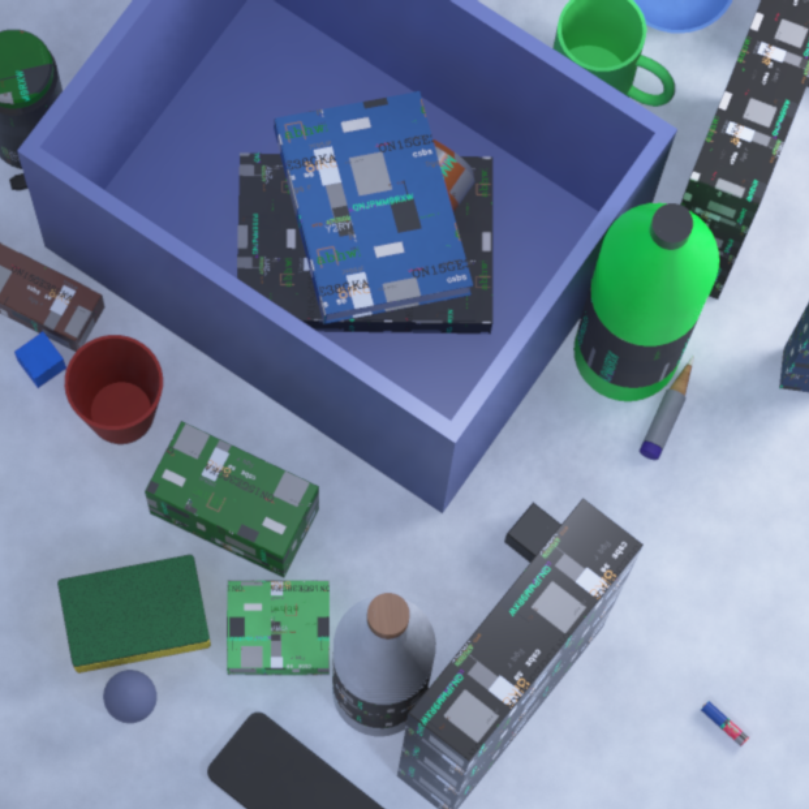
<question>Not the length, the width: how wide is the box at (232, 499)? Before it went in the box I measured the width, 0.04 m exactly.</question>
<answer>0.04 m</answer>
